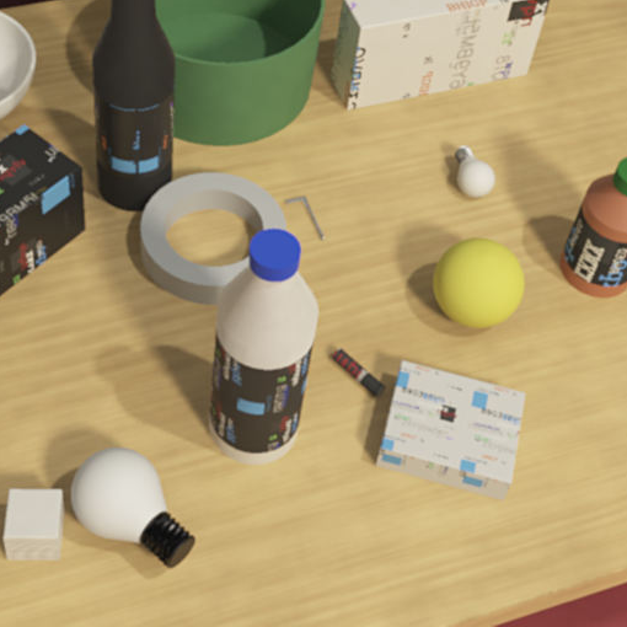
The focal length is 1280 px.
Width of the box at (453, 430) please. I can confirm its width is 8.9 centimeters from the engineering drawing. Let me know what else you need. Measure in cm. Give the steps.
True size ~ 8.9 cm (from the question)
Answer: 8.9 cm
